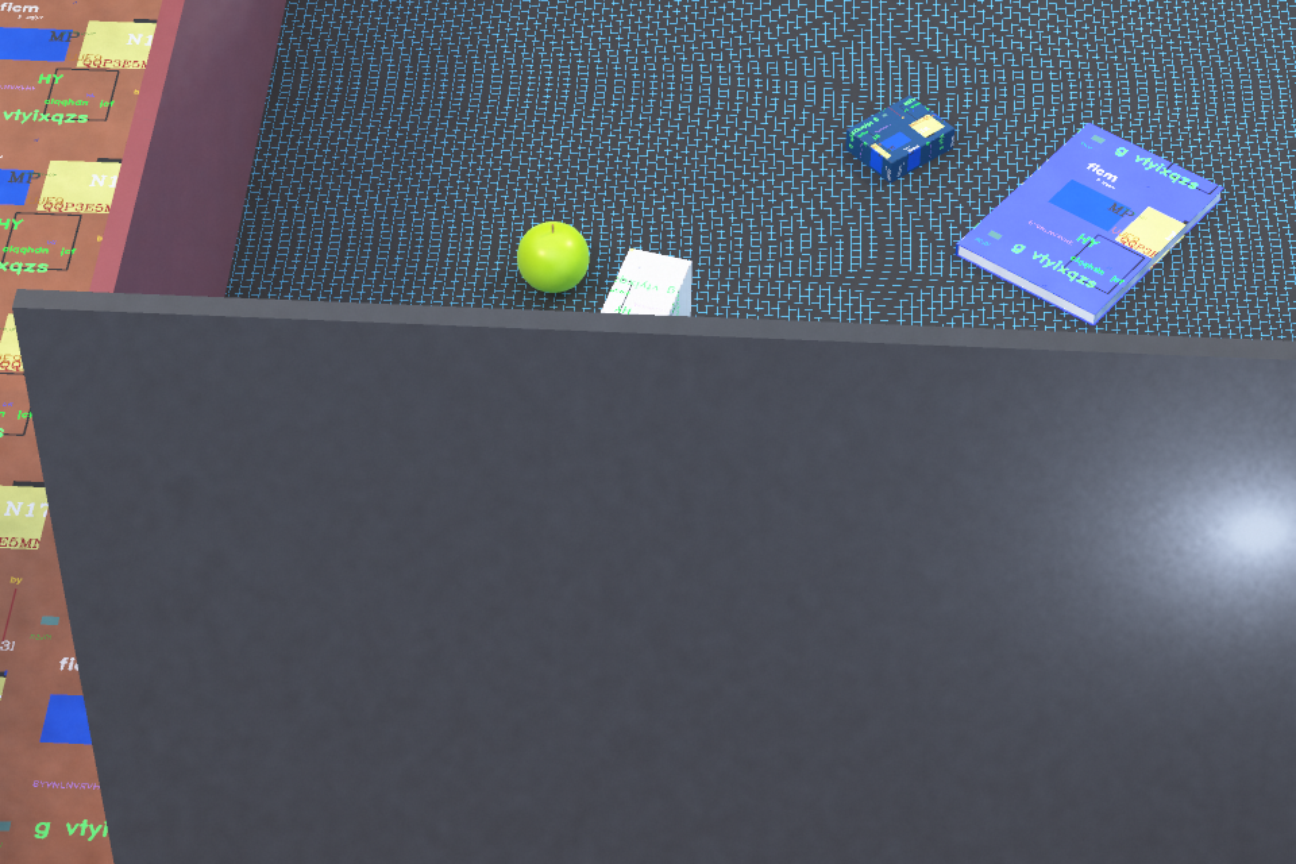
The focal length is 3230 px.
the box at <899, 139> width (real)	0.1 m
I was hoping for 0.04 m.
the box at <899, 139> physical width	0.1 m
